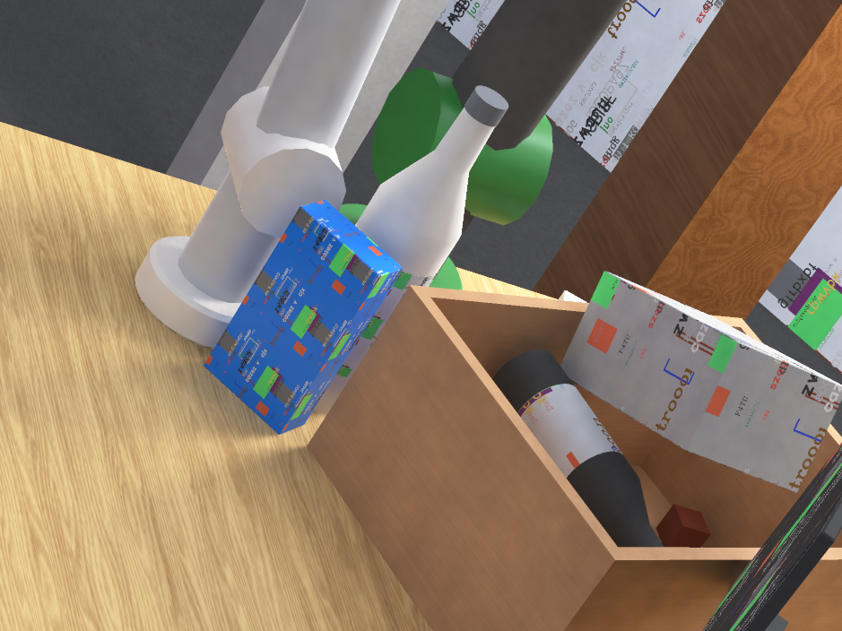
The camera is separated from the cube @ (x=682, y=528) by 2.27 meters.
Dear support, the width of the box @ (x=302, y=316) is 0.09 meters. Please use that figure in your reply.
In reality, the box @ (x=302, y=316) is 0.09 meters wide.
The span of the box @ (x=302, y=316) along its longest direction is 0.17 meters.
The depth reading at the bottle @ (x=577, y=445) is 2.01 meters.
